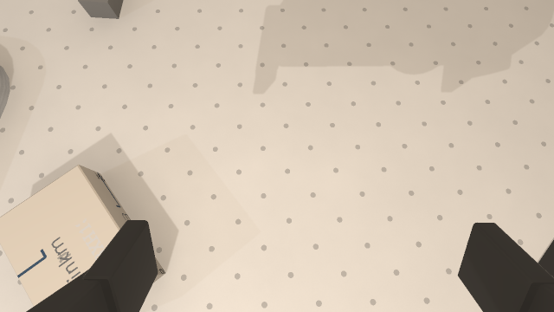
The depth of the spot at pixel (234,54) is 0.24 m.
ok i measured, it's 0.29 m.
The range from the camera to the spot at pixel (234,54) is 0.29 m.
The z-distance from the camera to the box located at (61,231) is 0.21 m.
